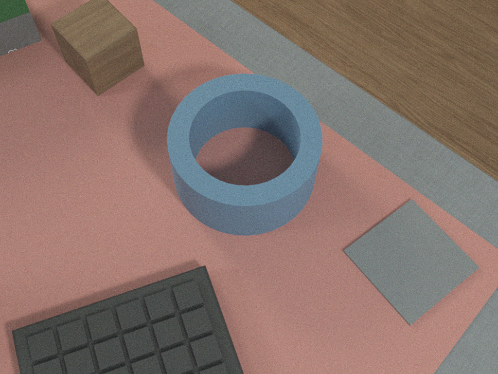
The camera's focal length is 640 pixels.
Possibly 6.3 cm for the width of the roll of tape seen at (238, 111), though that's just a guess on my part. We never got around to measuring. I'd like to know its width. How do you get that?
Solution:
Depth: about 42.8 cm
Opposite edges: (167, 138), (317, 168)
Apparent span = sqrt((317 - 167)^2 + (168 - 138)^2) = 153 px
Physical span = depth * apparent span / focal length = 42.8 * 153 / 640 = 10.2 cm
